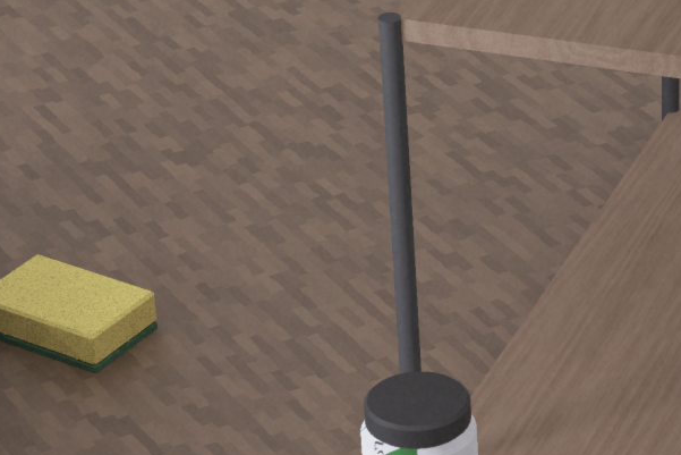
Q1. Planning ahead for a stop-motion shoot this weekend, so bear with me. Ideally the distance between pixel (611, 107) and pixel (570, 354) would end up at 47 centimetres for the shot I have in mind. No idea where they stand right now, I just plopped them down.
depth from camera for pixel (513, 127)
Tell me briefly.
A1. About 224 centimetres from the camera.

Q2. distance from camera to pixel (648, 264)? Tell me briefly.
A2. I'd say 203 centimetres.

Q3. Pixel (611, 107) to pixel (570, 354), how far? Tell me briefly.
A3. Looks like 36 centimetres.

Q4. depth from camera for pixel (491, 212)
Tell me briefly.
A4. 214 centimetres or so.

